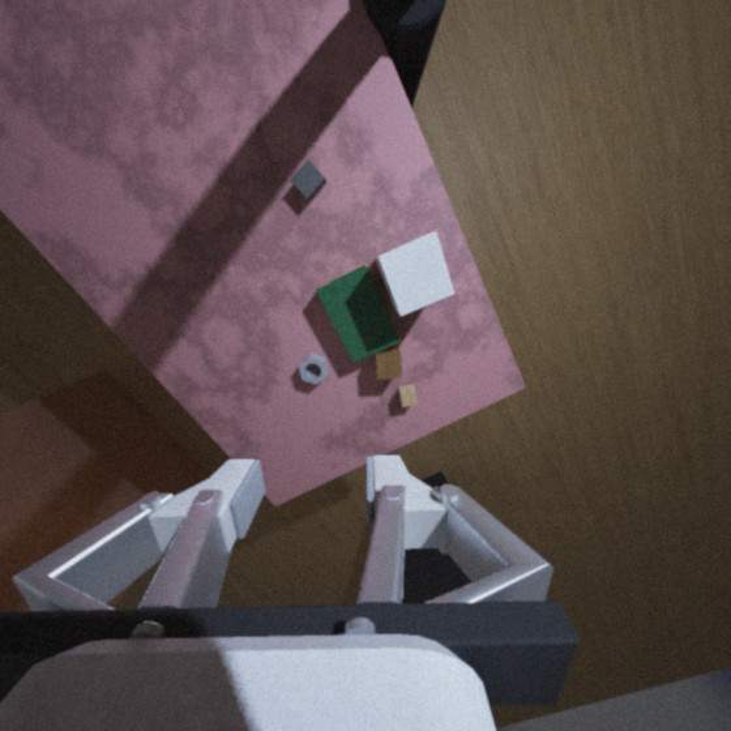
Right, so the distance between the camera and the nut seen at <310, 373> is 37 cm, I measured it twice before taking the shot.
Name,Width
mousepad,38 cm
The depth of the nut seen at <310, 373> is 37 cm.
